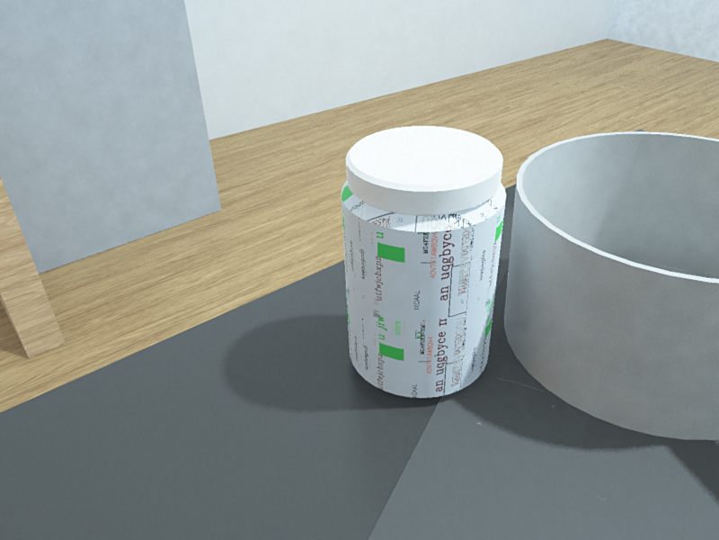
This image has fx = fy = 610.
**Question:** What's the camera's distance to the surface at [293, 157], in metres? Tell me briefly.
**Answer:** Somewhere near 2.589 metres.

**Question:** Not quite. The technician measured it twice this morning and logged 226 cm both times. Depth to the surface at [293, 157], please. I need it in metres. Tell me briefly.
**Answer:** From what you told me, 2.26 metres.

